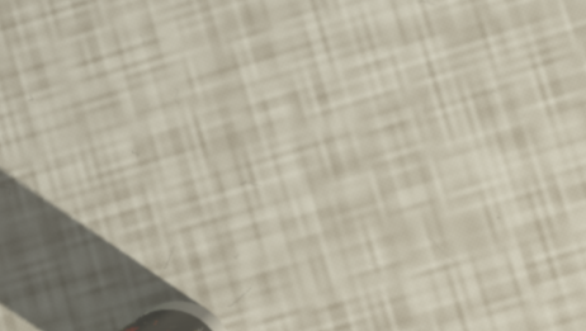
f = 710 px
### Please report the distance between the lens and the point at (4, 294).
29.1cm

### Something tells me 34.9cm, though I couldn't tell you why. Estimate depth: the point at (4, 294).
29.1cm

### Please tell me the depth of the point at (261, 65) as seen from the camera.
27.9cm

